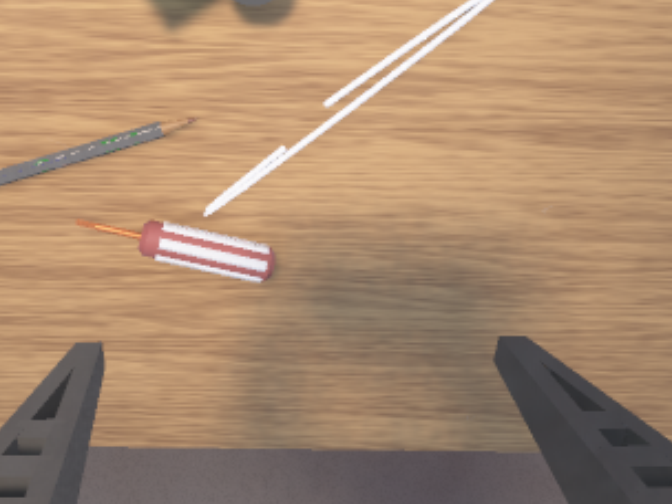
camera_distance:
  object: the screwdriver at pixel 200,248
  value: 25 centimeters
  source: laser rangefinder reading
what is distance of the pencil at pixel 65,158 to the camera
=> It's 22.7 centimeters away.
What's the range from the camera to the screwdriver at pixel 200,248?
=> 25 centimeters.
